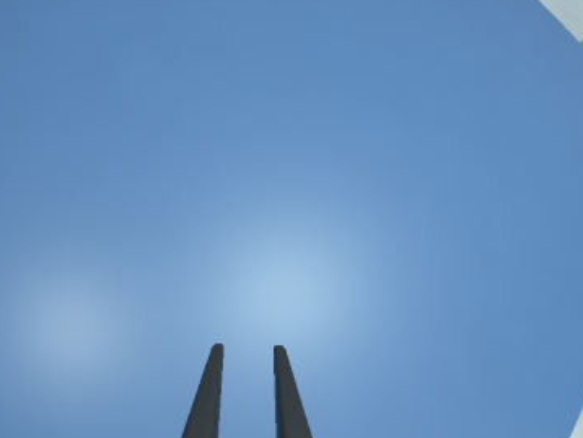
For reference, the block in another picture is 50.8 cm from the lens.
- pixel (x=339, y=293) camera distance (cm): 39
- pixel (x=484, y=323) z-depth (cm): 42.9
